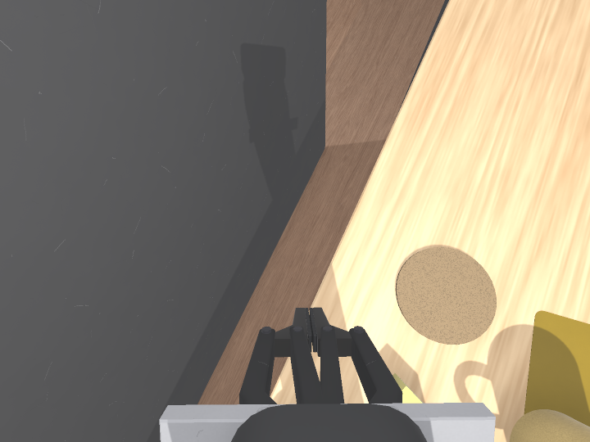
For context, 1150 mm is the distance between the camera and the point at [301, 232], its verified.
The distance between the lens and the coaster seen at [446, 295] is 252 mm.
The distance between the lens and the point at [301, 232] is 1150 mm.
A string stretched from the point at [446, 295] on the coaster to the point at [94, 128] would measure 369 mm.
